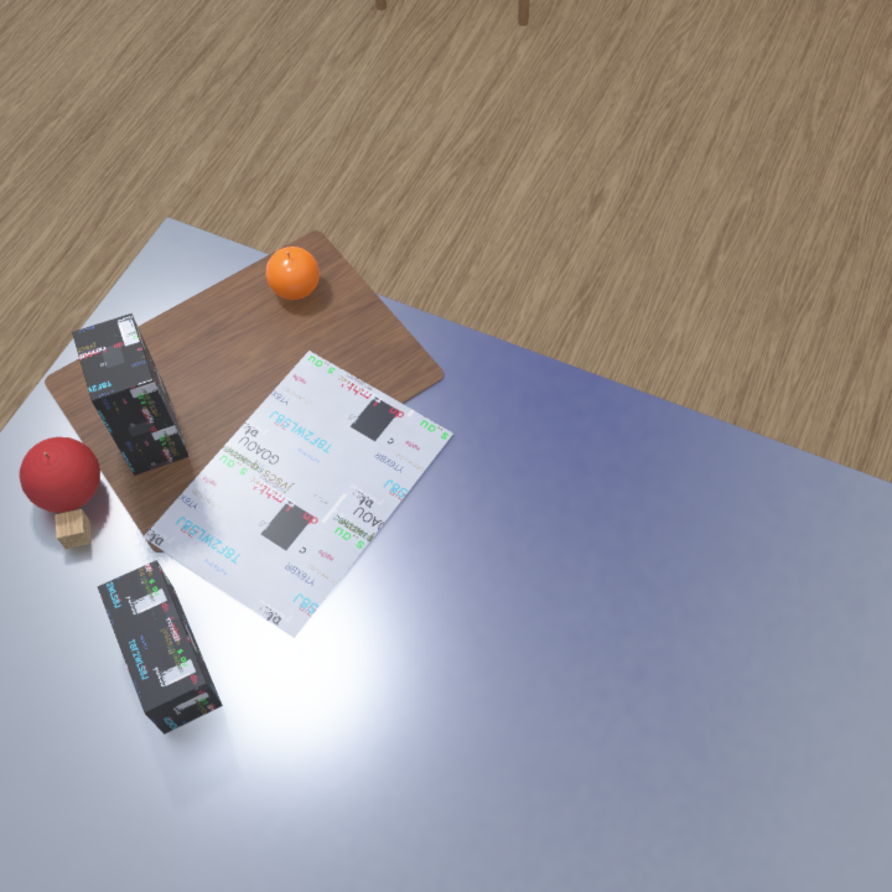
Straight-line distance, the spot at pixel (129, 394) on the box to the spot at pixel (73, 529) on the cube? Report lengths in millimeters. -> Around 174 millimeters.
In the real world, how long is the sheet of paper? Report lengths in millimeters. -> Around 294 millimeters.
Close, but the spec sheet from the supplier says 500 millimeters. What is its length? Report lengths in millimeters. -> 500 millimeters.
